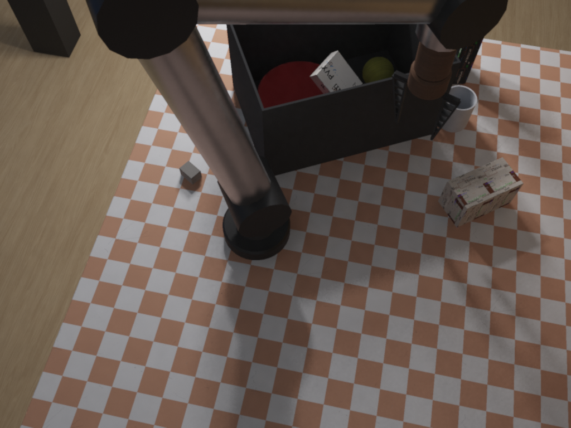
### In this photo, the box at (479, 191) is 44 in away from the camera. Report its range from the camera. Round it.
44 in

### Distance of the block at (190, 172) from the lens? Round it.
about 47 in

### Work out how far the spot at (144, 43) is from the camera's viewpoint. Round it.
about 23 in

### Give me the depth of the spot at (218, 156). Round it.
about 33 in

